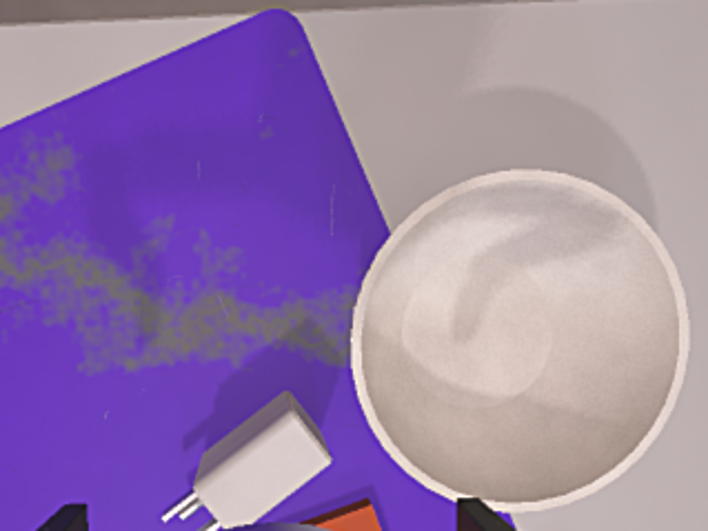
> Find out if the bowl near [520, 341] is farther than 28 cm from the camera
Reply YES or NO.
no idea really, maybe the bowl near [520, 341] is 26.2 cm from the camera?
NO
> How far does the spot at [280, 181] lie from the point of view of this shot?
18.7 cm
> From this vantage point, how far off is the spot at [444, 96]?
20.1 cm
